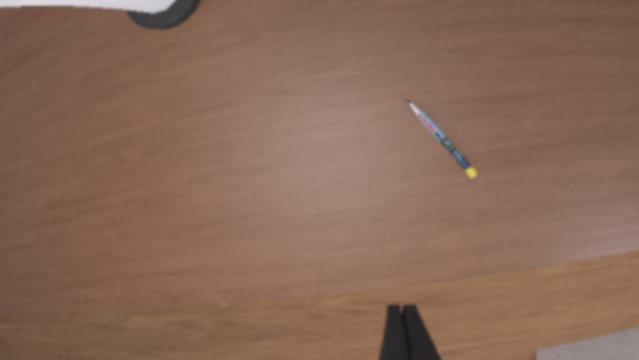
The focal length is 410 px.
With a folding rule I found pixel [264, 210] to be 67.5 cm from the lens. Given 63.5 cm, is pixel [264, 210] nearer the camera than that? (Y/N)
N

